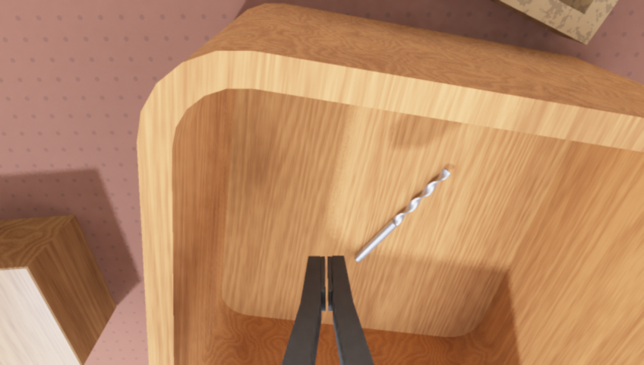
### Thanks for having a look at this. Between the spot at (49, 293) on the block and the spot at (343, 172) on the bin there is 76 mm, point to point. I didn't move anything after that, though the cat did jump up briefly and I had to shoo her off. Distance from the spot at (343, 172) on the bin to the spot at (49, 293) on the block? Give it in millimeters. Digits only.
76

